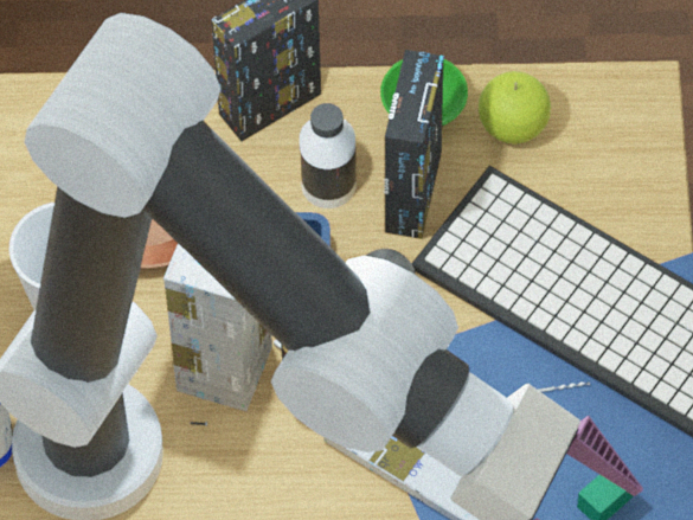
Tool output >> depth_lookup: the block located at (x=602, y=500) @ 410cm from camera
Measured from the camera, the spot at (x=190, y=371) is 417cm away.
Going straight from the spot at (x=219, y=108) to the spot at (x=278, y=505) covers 56cm.
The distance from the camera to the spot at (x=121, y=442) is 409cm.
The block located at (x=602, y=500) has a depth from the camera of 410cm.
